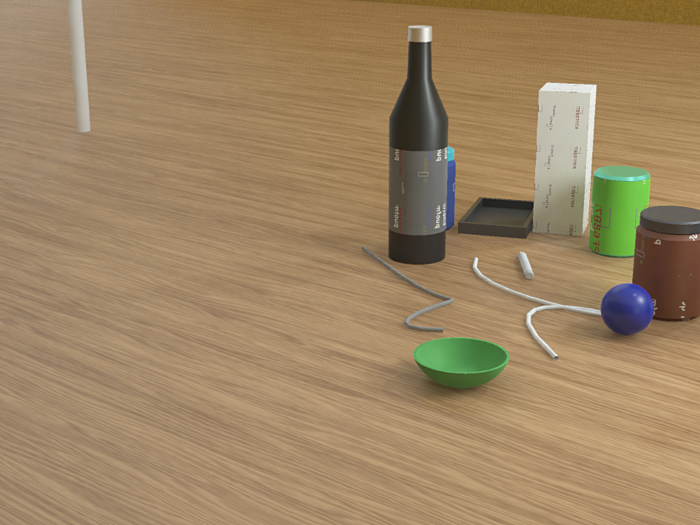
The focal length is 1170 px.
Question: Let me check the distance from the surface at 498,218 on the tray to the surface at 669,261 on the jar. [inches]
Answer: 18.1 inches.

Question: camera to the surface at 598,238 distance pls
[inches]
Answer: 61.1 inches.

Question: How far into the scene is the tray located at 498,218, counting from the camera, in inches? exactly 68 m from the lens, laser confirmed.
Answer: Roughly 68 inches. The 68 m figure must have the wrong number or unit.

